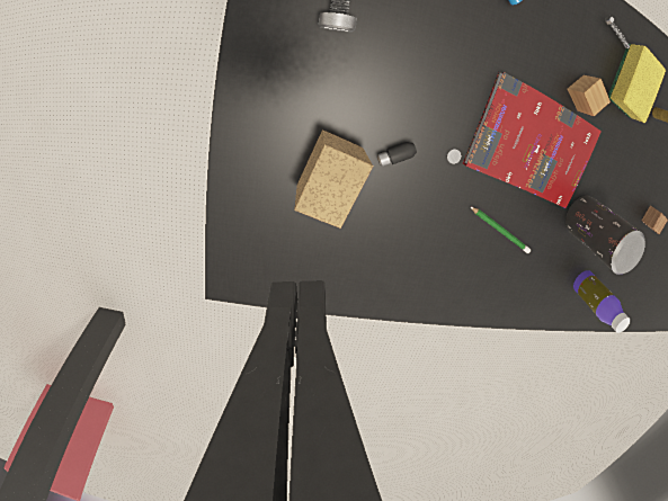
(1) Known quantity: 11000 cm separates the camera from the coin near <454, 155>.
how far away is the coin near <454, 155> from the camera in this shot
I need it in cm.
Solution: About 41.1 cm, going by the photo. Is 11000 cm a typo?
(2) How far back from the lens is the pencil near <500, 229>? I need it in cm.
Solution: That's 46 cm.
